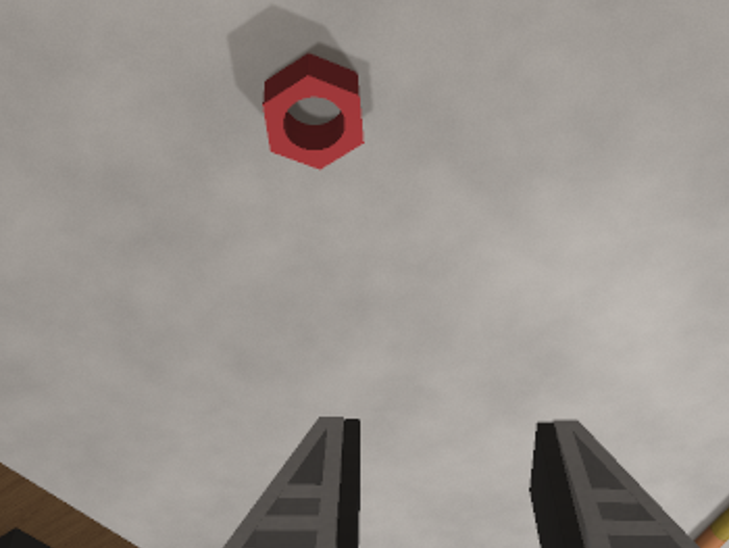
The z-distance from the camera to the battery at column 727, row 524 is 465 mm.
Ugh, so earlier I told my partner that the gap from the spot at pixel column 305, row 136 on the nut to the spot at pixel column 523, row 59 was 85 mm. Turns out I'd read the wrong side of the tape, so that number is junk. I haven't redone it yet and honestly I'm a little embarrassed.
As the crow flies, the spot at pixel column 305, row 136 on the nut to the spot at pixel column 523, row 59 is 80 mm.
